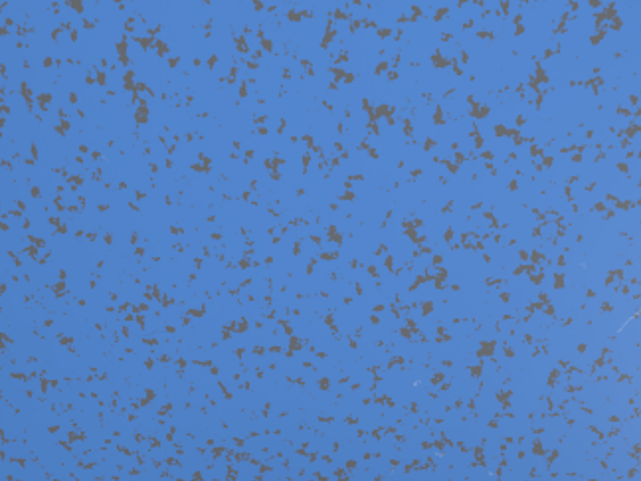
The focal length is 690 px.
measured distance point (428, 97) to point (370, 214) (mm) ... 23
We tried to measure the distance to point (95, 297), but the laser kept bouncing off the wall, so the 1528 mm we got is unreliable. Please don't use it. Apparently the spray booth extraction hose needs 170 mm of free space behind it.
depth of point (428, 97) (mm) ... 120
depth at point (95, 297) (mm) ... 135
